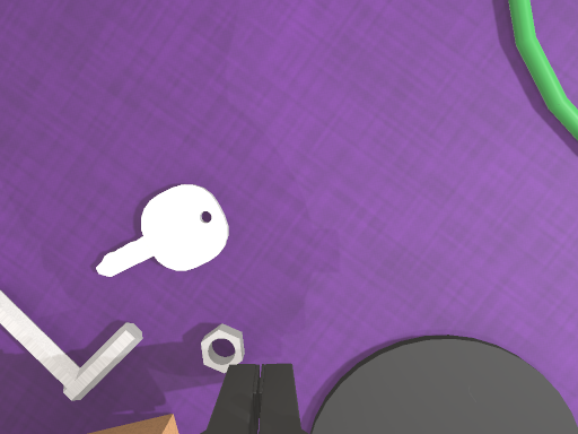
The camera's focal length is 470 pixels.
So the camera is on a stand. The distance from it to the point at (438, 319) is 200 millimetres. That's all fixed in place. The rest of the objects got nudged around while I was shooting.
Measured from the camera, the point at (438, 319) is 200 millimetres away.
